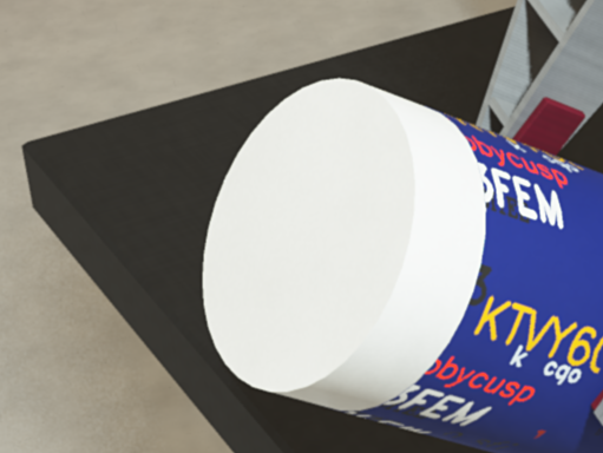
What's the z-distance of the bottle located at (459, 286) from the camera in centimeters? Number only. 40.2
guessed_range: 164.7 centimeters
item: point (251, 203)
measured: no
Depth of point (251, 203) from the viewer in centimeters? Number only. 42.8
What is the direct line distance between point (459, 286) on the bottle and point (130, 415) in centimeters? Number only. 204.8
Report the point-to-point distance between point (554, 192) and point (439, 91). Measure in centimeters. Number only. 55.7
